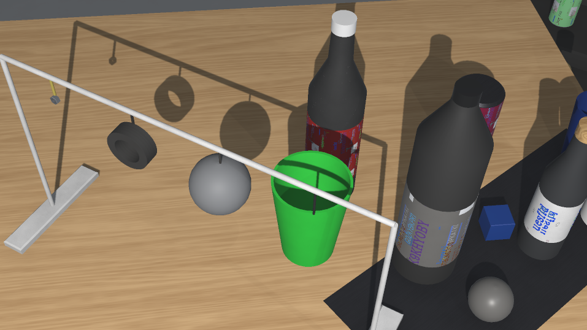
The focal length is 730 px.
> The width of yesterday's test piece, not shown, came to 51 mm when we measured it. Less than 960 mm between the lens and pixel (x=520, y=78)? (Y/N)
N
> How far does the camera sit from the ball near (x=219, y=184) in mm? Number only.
751
